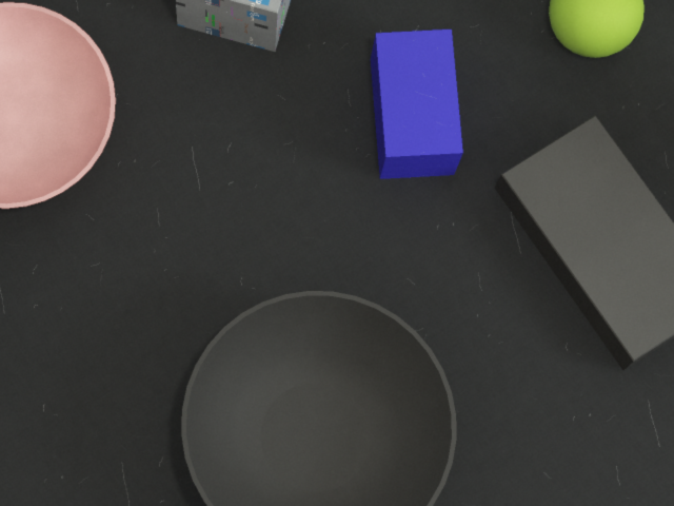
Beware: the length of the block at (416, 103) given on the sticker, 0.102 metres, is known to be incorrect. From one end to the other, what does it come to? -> 0.095 metres
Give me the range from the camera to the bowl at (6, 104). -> 1.233 metres
